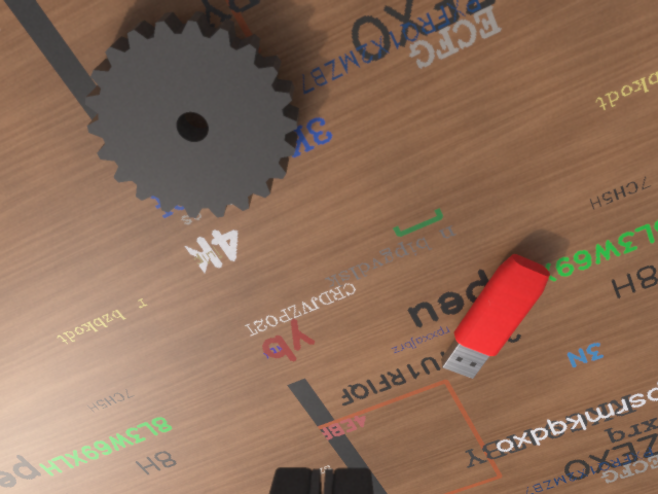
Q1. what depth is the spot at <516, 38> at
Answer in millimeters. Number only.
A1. 178

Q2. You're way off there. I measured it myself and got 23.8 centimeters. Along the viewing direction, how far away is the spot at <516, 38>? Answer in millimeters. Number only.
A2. 238

